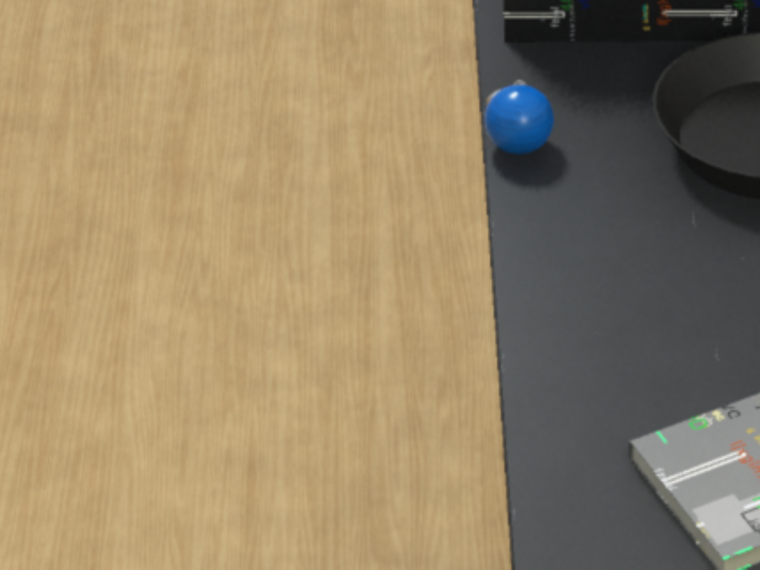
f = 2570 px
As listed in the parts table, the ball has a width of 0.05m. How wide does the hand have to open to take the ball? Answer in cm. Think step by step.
Actual size = 5.0 cm (your figure)
No estimate is needed, so the answer is 5.0 cm.
